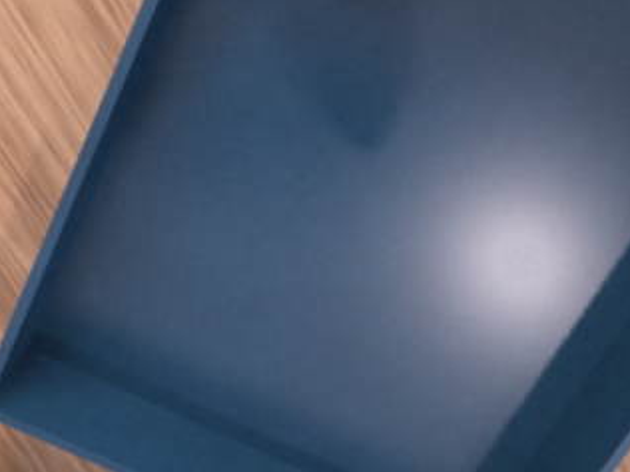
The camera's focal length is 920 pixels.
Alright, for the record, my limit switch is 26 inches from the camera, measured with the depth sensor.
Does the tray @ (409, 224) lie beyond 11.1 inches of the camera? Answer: no
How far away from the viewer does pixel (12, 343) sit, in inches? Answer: around 8.5 inches
